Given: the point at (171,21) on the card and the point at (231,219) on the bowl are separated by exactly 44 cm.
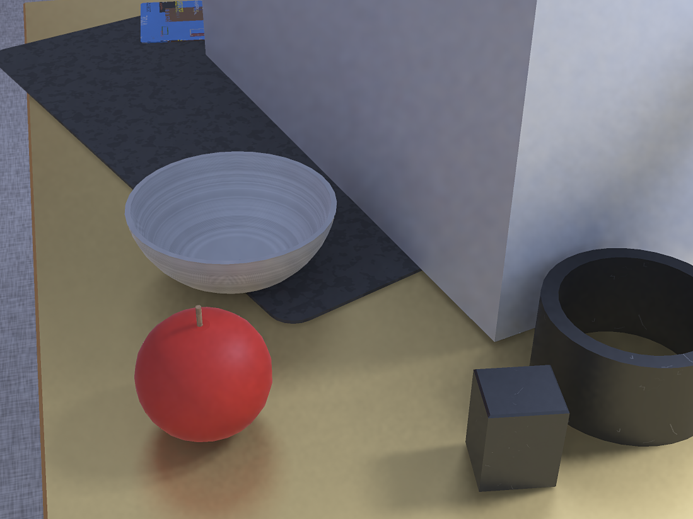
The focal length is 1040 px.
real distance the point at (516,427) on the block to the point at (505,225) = 14.6 cm.
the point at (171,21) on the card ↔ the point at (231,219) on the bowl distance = 44 cm.
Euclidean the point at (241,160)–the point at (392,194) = 12.4 cm.
